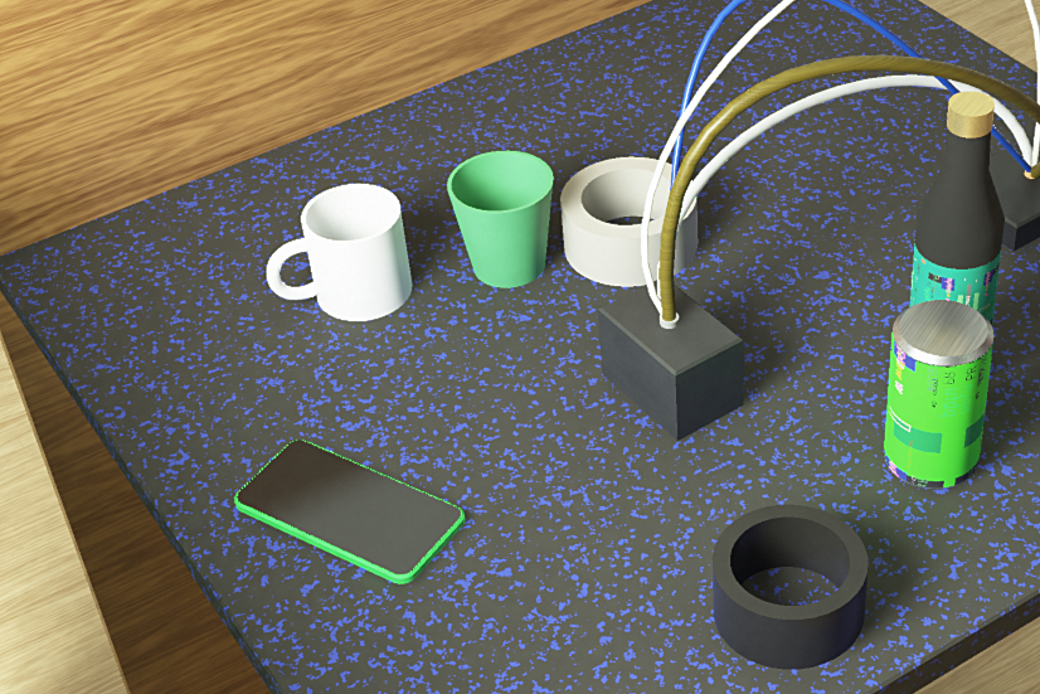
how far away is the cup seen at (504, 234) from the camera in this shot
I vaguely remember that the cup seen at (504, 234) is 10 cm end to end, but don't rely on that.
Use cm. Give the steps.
True span ~ 10.8 cm
Opposite edges: (499, 151), (499, 286)
Span in pixels = 286 - 151 = 135 px
Focal length ~ 1830 px
Depth = focal length * true span / span in pixels = 1830 * 10.8 / 135 = 146.4 cm
